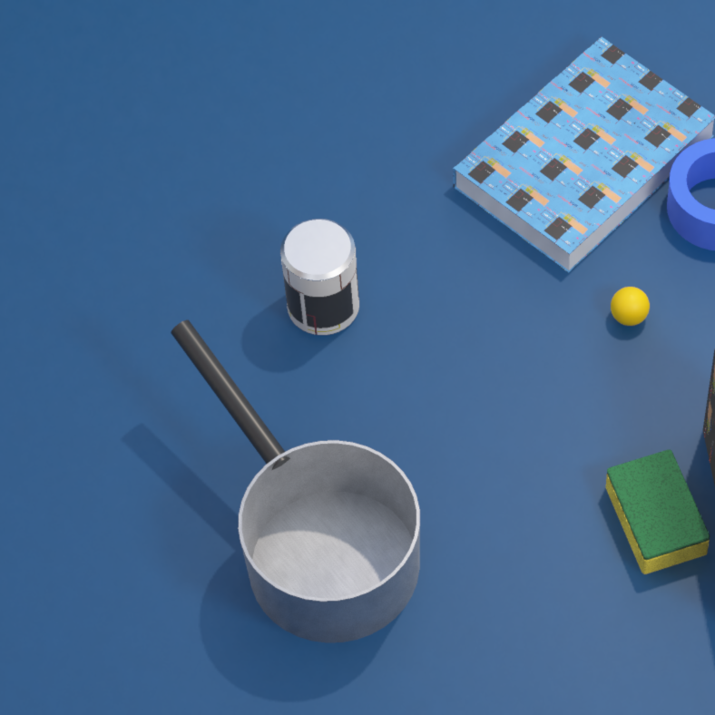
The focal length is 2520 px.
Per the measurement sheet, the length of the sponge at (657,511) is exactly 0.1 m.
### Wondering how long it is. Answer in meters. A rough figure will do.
0.1

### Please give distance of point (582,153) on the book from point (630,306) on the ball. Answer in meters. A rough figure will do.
0.2

